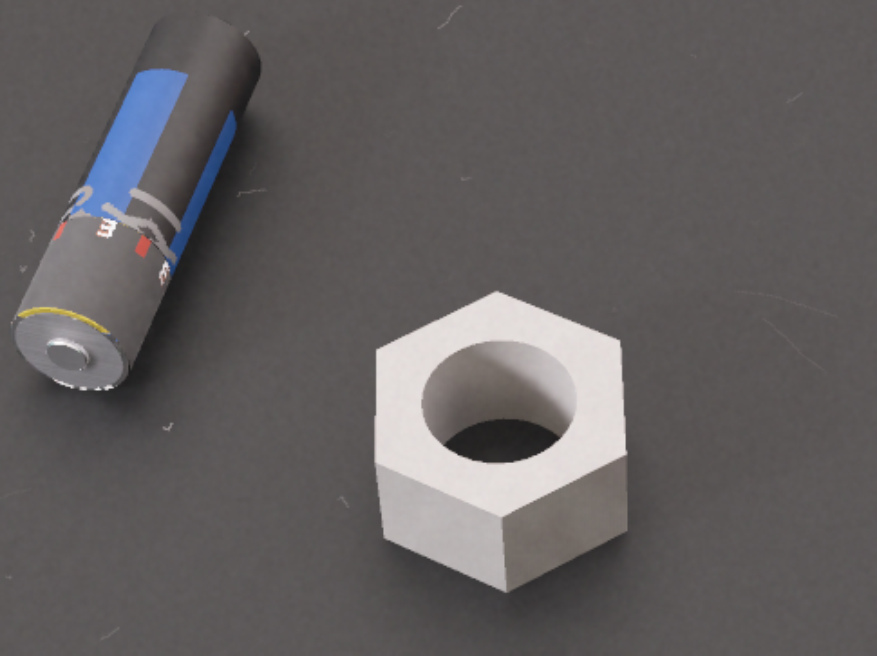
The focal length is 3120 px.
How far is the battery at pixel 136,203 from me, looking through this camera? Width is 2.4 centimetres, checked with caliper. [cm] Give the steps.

Actual size ≈ 2.4 cm (as stated)
Edges: (84, 174), (192, 226)
Size in pixels = √((192 - 84)² + (226 - 174)²) = 120 px
Depth = focal length · actual size / size in pixels = 3120 · 2.4 / 120 = 62.4 cm
